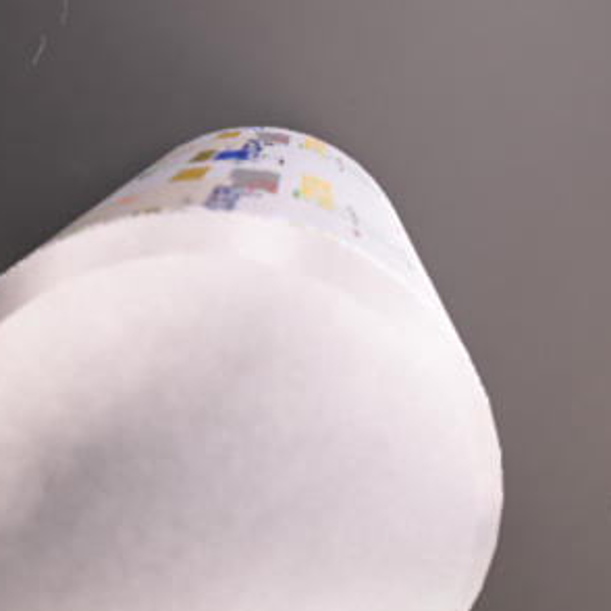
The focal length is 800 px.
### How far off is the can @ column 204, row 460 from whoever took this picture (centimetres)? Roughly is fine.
10 cm

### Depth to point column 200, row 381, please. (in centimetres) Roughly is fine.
9 cm

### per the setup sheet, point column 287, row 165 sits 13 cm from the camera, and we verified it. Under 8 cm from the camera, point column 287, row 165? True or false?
false

